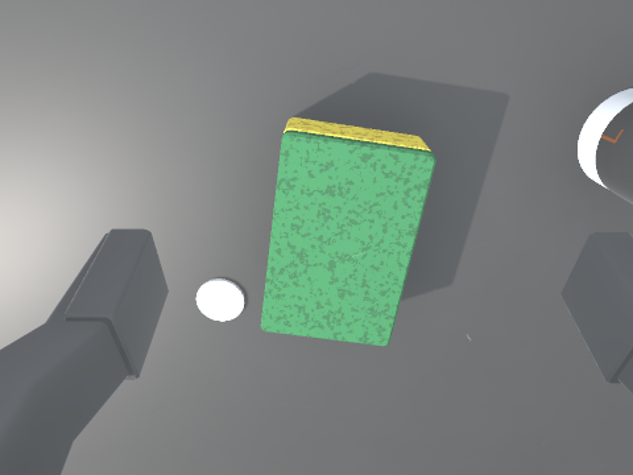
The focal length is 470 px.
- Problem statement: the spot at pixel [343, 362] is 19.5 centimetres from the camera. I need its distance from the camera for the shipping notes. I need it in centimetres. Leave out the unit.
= 19.5
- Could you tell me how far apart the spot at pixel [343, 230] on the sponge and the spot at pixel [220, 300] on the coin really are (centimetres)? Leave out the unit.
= 6.5
